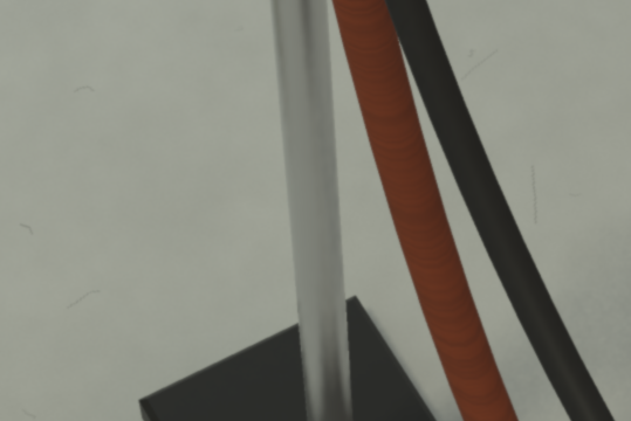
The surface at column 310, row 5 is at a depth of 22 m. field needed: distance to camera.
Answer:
It looks closer to 22 inches, so I'd double-check that 22 m.
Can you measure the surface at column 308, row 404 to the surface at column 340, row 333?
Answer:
Estimated: 1.5 inches.
